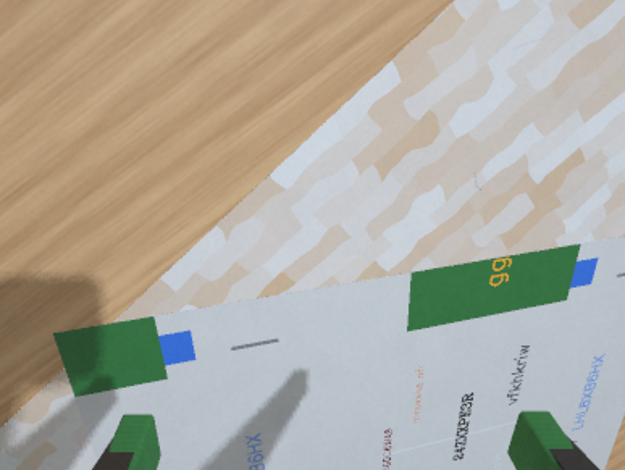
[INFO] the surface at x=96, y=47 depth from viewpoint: 13.2 centimetres
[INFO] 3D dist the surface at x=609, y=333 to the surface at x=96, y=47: 27.4 centimetres
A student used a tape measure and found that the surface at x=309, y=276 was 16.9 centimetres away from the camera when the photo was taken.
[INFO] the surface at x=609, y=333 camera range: 23 centimetres
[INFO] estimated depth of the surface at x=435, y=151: 16.5 centimetres
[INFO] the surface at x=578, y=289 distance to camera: 21.2 centimetres
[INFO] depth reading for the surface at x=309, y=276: 16.9 centimetres
